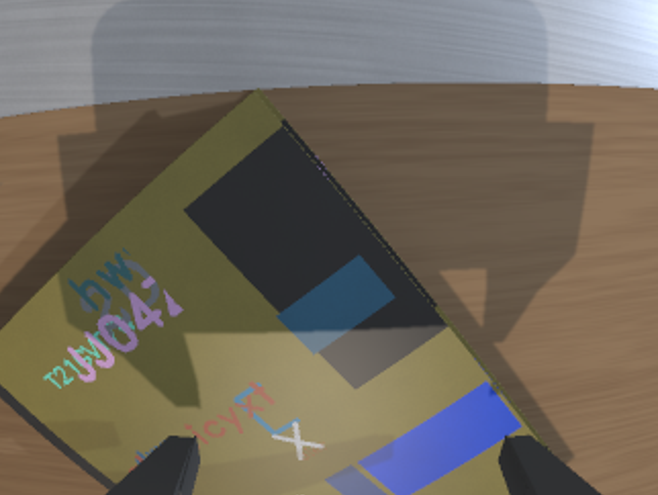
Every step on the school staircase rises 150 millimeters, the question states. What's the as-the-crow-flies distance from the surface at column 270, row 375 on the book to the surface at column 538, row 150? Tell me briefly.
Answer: About 100 millimeters.
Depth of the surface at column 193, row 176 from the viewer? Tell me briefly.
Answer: Maybe 124 millimeters.
